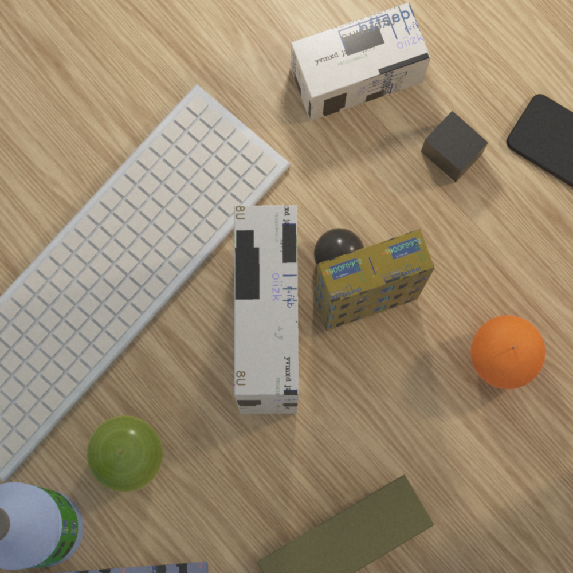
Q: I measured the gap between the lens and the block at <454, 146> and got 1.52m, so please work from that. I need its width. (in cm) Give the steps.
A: Distance ≈ 152.0 cm, as given
Endpoints: (434, 129), (473, 163)
Size in pixels = √((473 - 434)² + (163 - 129)²) = 52 px
Focal length ≈ 1510 px
Real size = distance × size in pixels / focal length = 152.0 × 52 / 1510 = 5.2 cm
